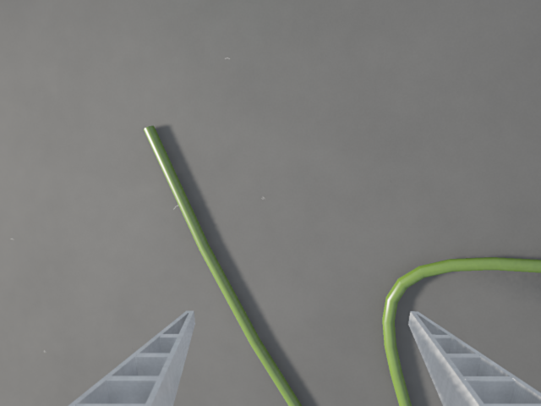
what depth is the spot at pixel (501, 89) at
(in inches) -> 6.4 inches
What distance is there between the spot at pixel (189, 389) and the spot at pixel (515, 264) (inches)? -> 7.5 inches
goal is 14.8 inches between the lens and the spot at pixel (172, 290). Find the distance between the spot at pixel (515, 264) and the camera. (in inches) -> 6.4 inches
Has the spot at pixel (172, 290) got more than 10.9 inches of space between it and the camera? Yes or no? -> no
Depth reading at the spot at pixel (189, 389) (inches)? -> 8.6 inches
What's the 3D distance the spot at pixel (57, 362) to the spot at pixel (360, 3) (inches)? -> 11.2 inches
